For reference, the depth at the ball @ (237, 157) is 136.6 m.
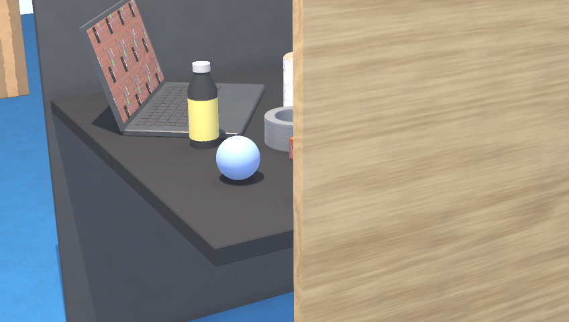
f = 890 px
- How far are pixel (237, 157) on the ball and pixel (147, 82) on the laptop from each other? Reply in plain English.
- About 48.8 cm, straight-line.
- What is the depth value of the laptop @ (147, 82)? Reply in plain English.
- Around 178.3 cm.
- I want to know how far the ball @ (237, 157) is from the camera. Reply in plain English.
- That 136.6 m doesn't fit this picture. I'd estimate 136.6 cm.
